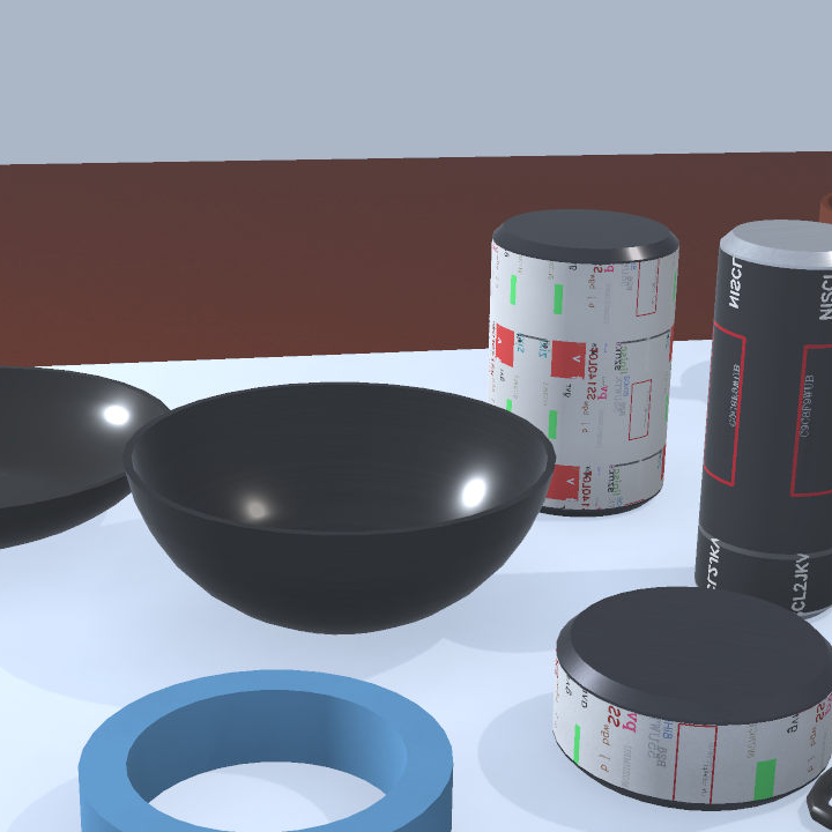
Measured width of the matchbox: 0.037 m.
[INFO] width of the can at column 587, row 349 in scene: 0.072 m.
